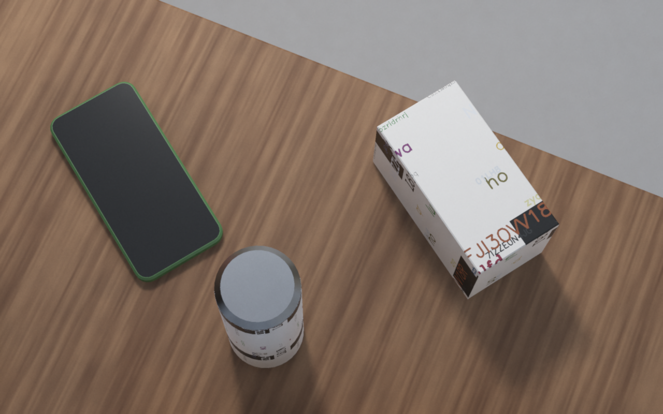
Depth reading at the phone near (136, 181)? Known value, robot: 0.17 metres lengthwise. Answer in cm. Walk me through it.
Physical span ≈ 17.0 cm, as given
Edge pixels: (88, 99), (185, 262)
Span in pixels = √((185 − 88)² + (262 − 99)²) = 190 px
Focal length ≈ 1240 px
Distance = focal length × physical span ÷ span in pixels = 1240 × 17.0 ÷ 190 = 110.9 cm
